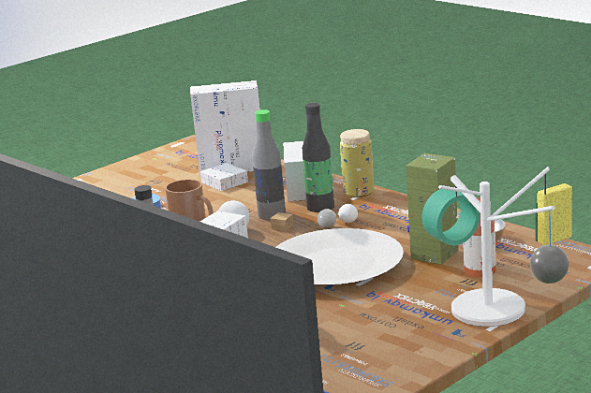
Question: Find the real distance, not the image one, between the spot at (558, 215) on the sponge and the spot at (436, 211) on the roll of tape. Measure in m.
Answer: ~0.22 m

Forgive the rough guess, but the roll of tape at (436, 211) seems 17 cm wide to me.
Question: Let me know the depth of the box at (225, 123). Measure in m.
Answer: It's 3 m away.

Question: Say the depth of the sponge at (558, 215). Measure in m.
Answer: Somewhere near 2.35 m.

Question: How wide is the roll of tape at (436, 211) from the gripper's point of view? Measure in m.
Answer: Probably around 0.11 m.

